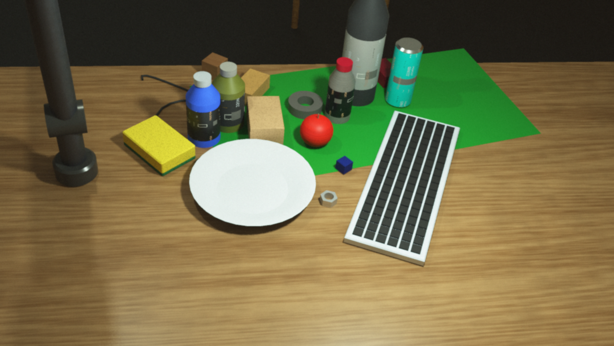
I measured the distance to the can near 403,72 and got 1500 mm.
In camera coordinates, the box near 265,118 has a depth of 1418 mm.
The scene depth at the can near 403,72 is 1500 mm.
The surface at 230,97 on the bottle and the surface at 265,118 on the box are 84 mm apart.
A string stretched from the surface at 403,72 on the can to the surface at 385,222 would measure 390 mm.
